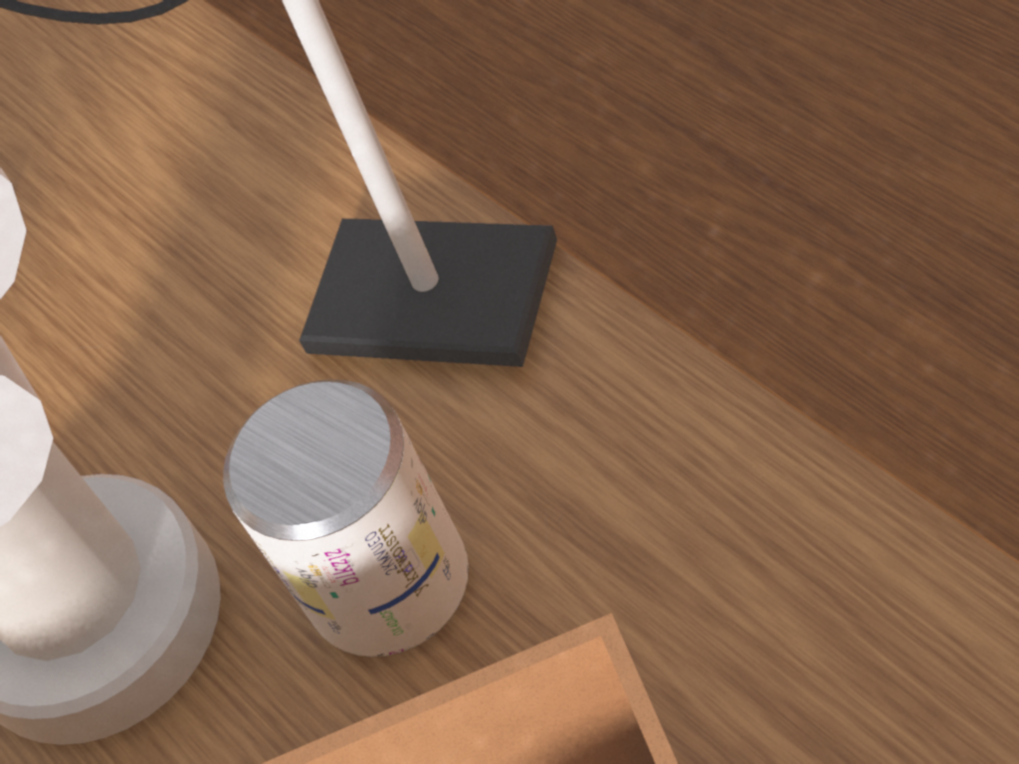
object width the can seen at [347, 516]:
7 centimeters.
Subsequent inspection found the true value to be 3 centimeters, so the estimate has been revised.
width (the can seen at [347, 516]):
3 centimeters.
